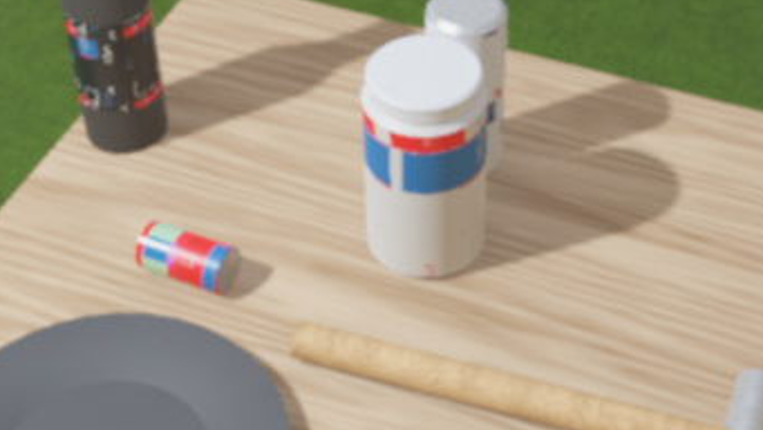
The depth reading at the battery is 1079 mm.
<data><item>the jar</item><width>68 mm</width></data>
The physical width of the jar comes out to 68 mm.
